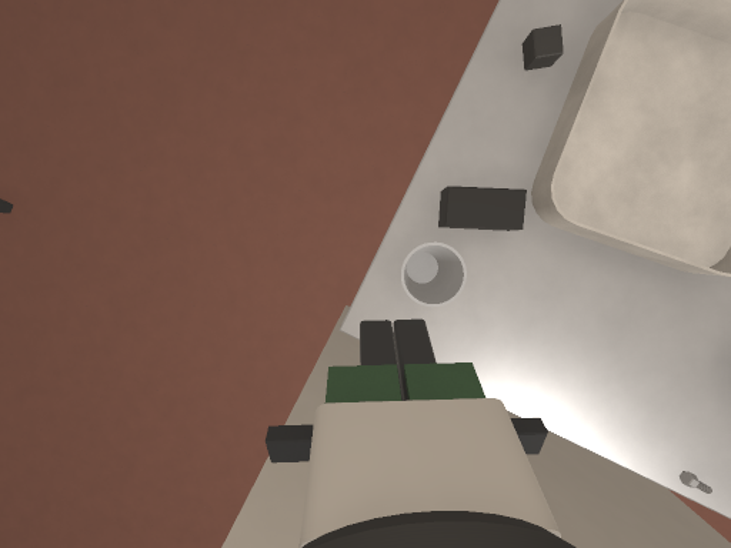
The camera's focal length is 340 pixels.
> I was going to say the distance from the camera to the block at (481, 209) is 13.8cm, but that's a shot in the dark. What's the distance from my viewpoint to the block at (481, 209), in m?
~0.381 m
